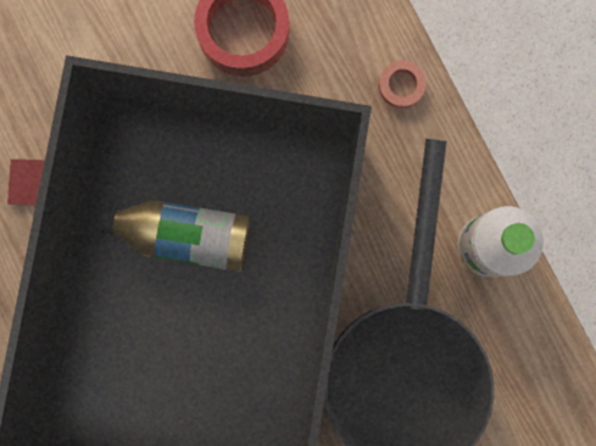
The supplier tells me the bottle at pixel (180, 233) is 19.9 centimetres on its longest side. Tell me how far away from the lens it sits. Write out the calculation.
Physical size ≈ 19.9 cm (your figure)
Edges: (101, 220), (245, 244)
Apparent size = sqrt((245 - 101)^2 + (244 - 220)^2) = 146 px
Focal length ≈ 1080 px
Distance from the camera = focal length * physical size / apparent size = 1080 * 19.9 / 146 = 147.2 cm
